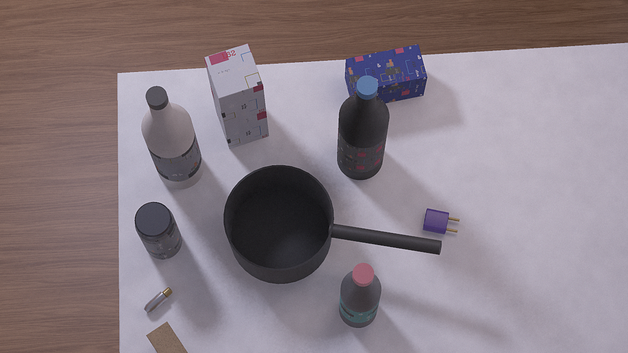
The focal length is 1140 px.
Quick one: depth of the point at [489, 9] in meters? ~3 meters
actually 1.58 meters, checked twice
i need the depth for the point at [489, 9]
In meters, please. 1.58 meters
